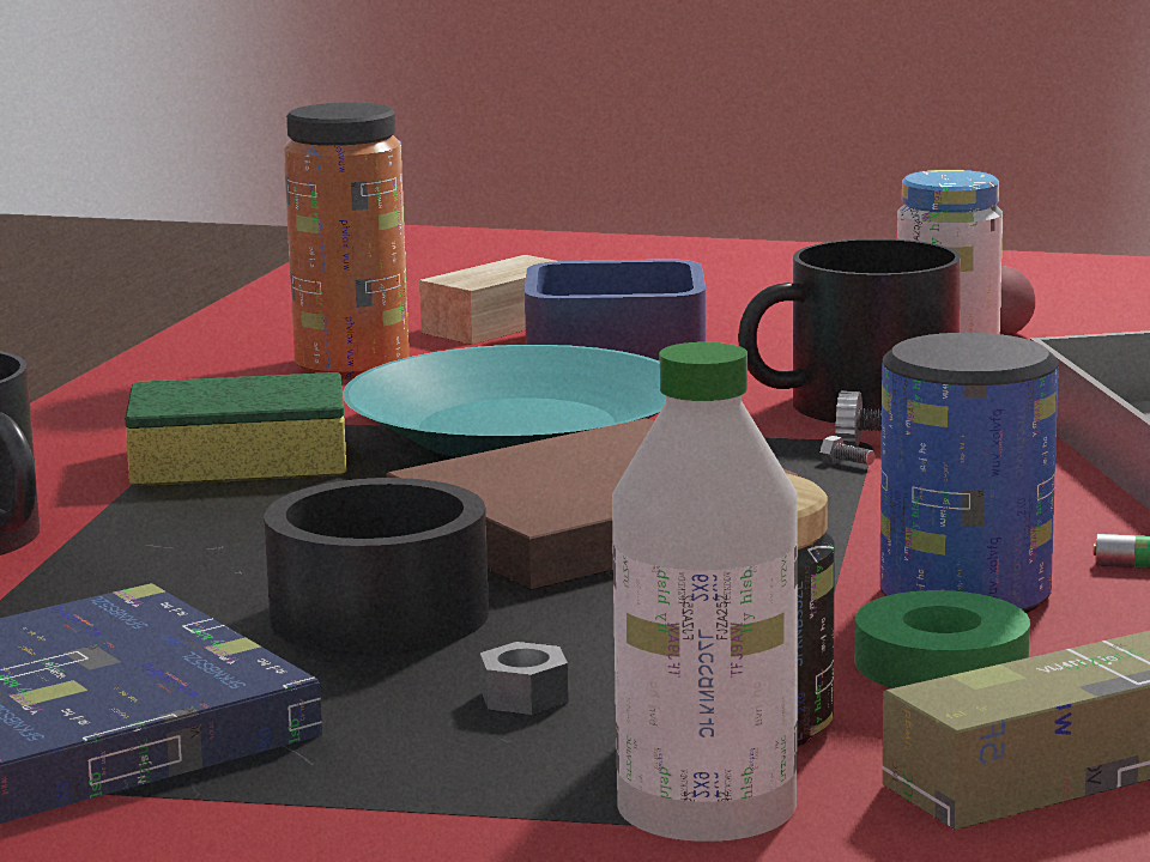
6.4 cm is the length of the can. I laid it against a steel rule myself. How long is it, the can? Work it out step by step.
Physical size ≈ 6.4 cm (from the question)
There's nothing to calculate: the length is 6.4 cm.
